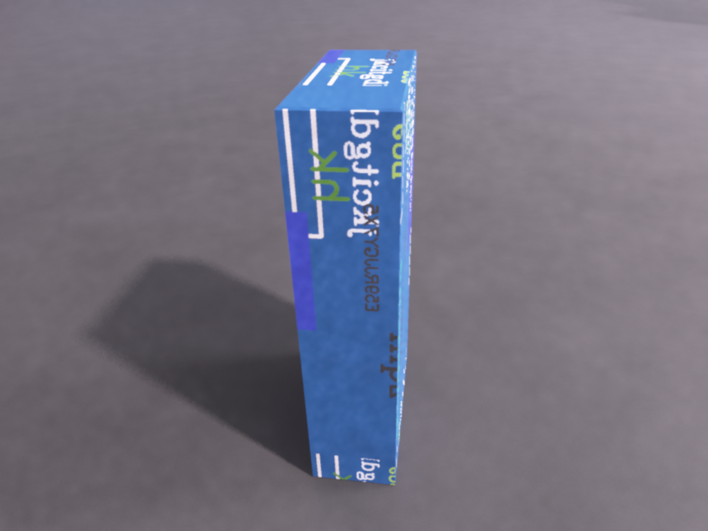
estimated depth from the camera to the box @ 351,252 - 18.8 cm
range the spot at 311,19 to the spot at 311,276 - 154.3 cm
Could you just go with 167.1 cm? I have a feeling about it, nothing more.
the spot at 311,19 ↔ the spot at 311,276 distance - 154.3 cm
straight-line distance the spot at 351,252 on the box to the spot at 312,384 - 6.7 cm
